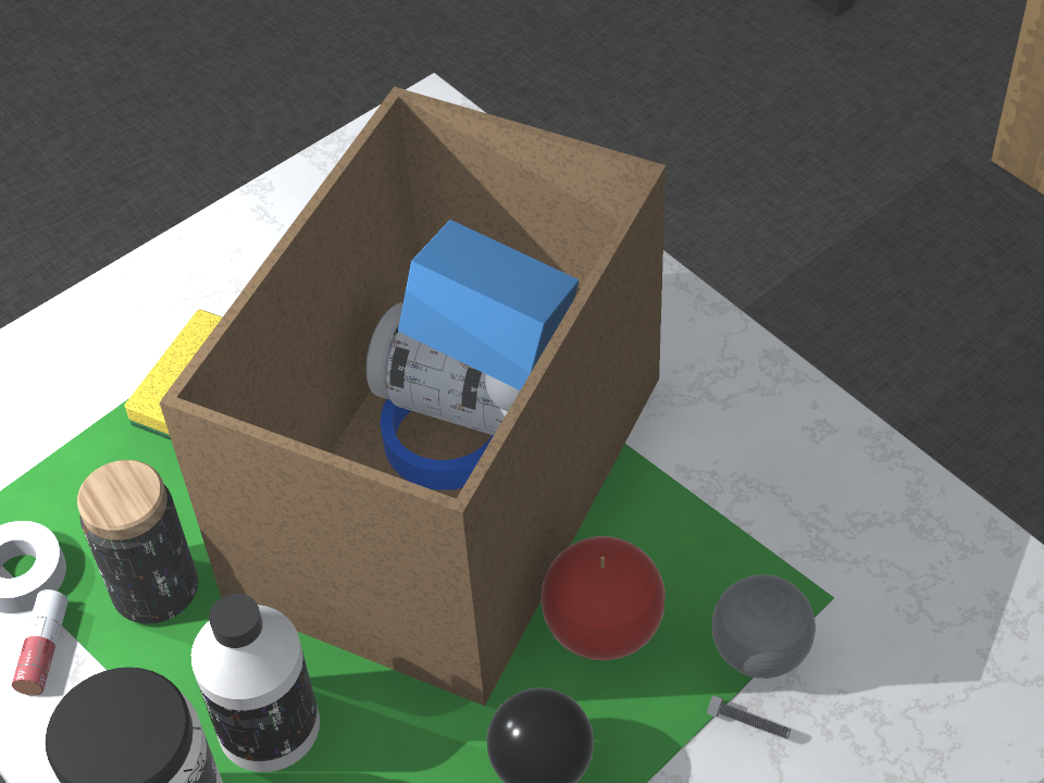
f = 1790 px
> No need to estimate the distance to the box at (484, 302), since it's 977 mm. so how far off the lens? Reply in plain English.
977 mm from the camera.
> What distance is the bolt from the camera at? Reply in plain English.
It's 1004 mm away.
